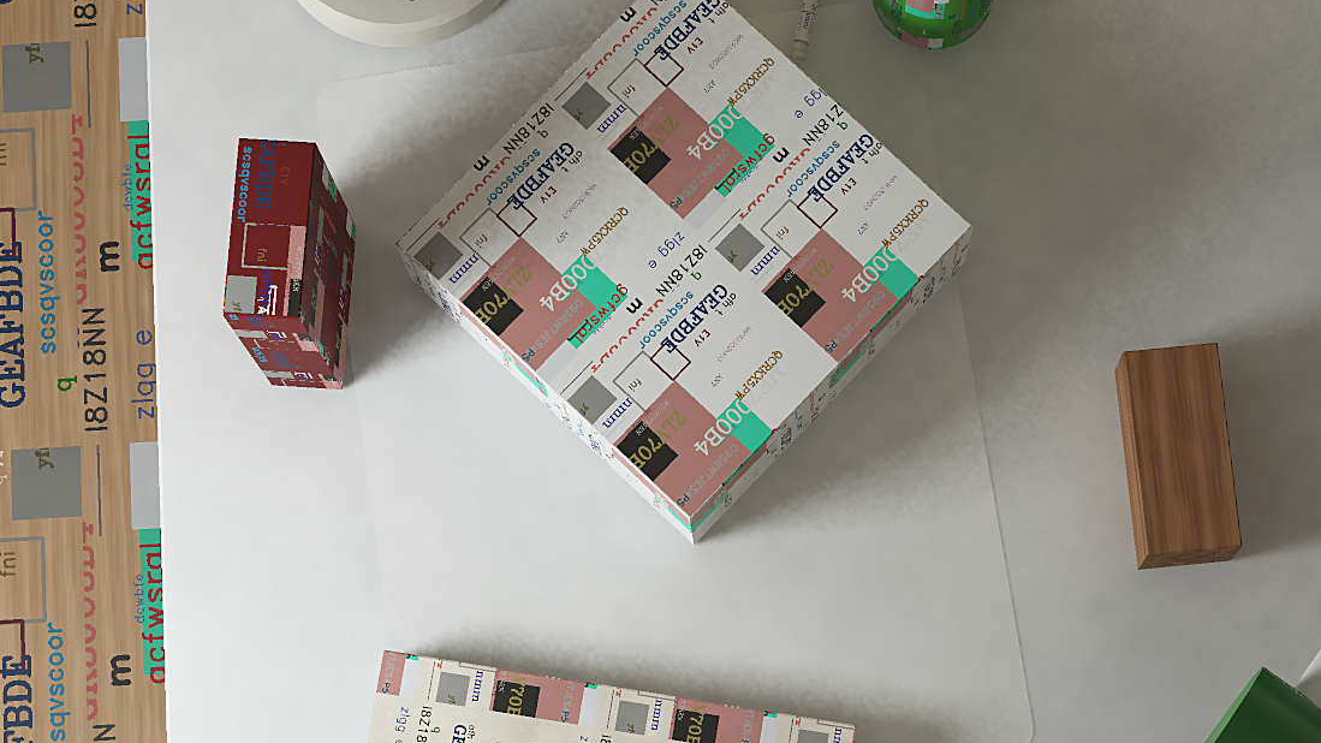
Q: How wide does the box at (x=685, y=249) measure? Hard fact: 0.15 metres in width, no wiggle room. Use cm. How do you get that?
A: Actual size ~ 15.0 cm (as stated)
So the width is 15.0 cm.
